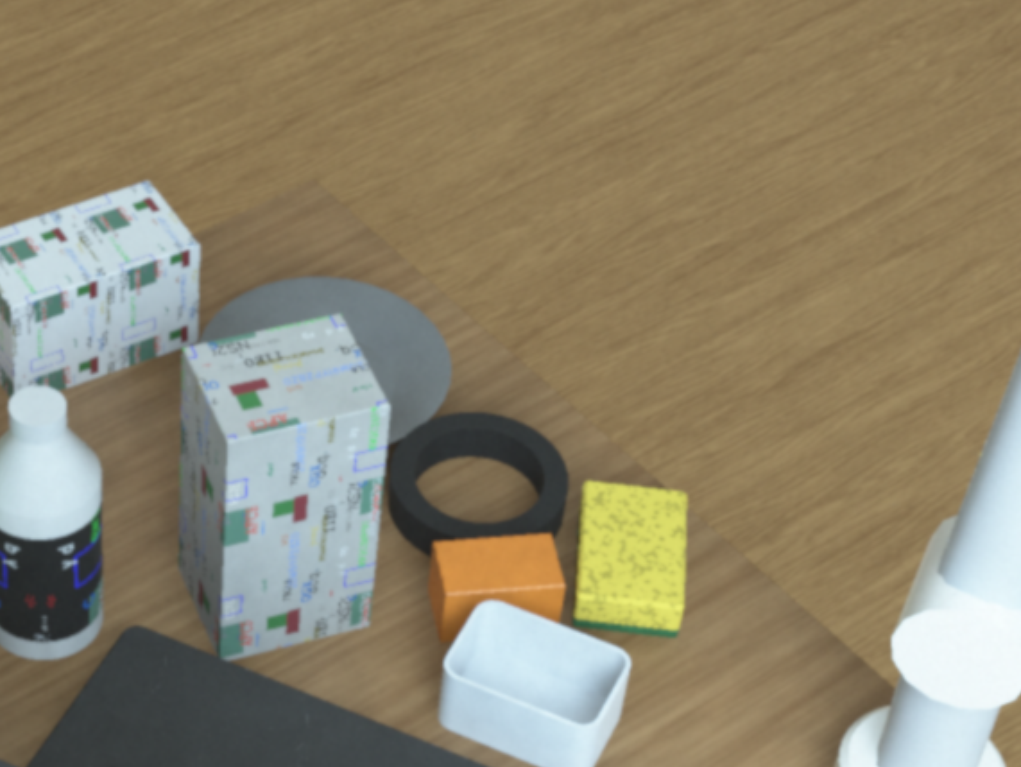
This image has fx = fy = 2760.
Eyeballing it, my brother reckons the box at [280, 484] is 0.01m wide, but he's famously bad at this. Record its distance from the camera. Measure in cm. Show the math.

Physical span ≈ 11.3 cm
Endpoints: (179, 485), (382, 489)
Apparent span = sqrt((382 - 179)^2 + (489 - 485)^2) = 203 px
Distance from the camera = focal length * physical span / apparent span = 2760 * 11.3 / 203 = 153.6 cm
